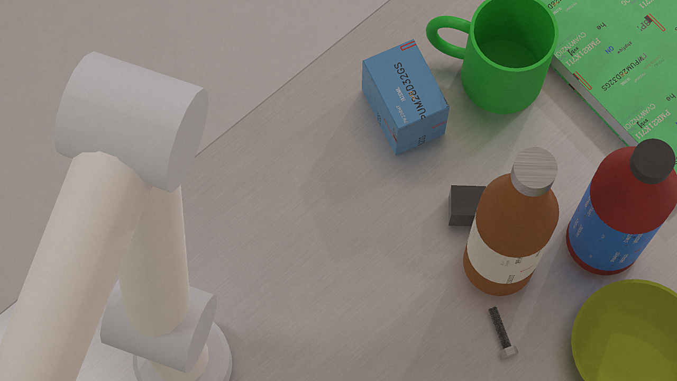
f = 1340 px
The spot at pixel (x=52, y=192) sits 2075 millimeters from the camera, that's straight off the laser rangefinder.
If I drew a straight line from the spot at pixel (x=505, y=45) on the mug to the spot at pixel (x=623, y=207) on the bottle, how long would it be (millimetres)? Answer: 254
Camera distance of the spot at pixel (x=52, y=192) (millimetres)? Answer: 2075
